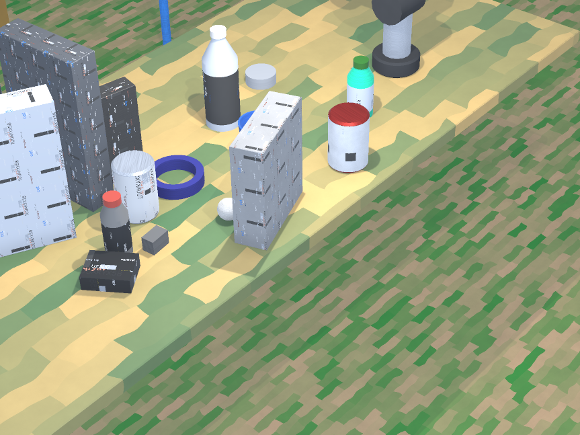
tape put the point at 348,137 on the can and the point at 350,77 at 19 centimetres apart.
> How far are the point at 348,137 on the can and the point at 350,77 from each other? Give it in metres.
0.19 meters
